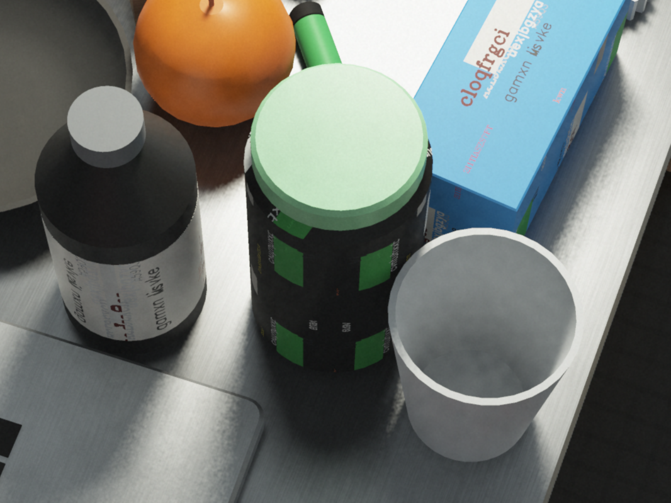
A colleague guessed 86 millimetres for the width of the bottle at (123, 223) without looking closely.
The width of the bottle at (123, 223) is 65 millimetres.
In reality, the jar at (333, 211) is 74 millimetres wide.
